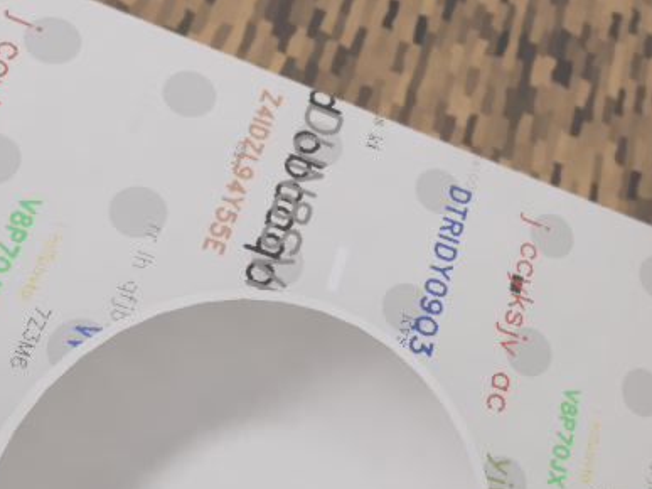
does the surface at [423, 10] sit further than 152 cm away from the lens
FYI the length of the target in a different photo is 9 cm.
No.
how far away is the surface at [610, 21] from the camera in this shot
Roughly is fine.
132 cm from the camera.
